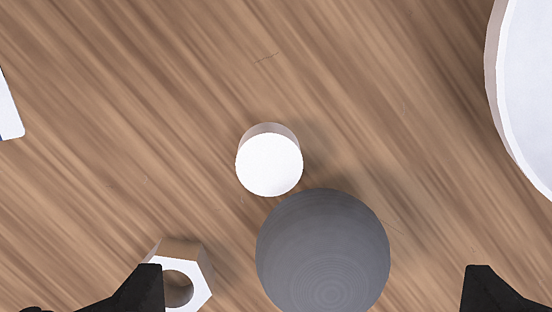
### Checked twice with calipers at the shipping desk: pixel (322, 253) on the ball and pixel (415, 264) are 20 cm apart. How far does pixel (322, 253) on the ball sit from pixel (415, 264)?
I get 20 cm.

